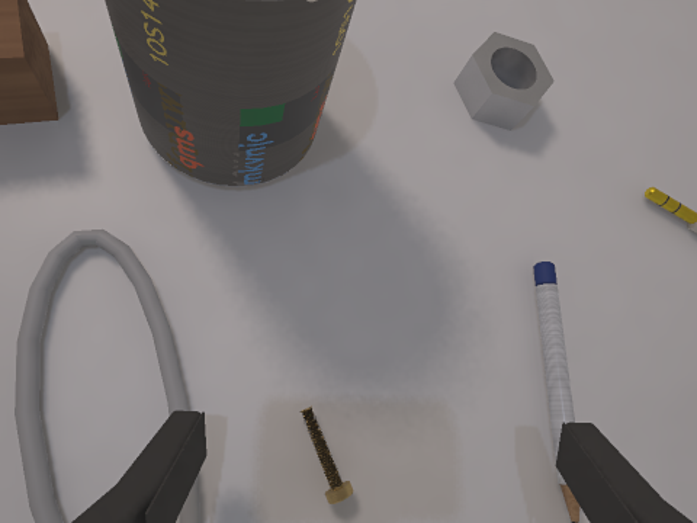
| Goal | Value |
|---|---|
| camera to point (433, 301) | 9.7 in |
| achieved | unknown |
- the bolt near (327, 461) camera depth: 6.4 in
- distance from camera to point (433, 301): 7.8 in
